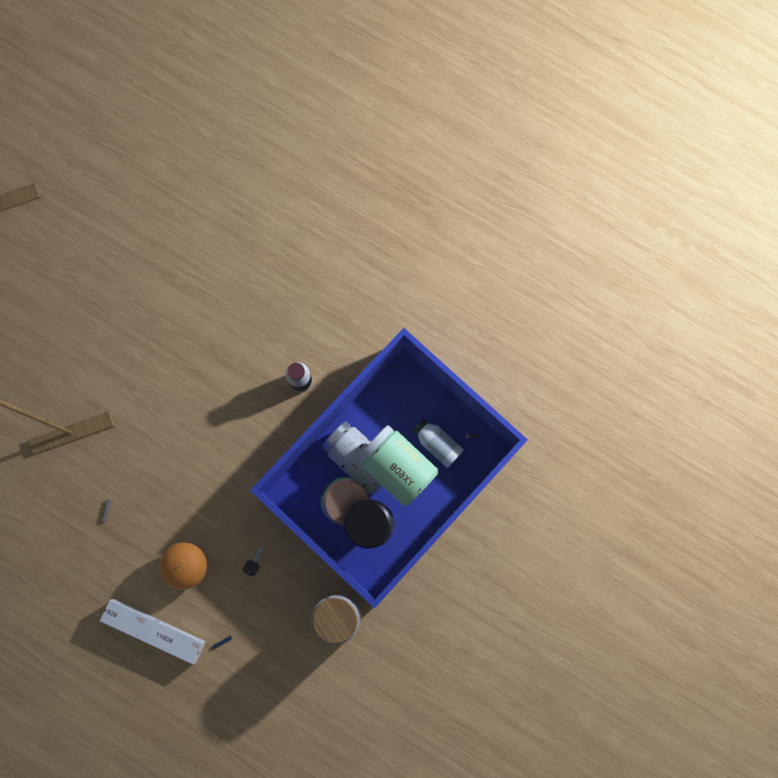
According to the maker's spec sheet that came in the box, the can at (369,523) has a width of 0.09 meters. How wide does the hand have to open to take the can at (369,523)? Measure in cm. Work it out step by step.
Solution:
True span = 9.0 cm (as stated)
There's nothing to calculate: the width is 9.0 cm.
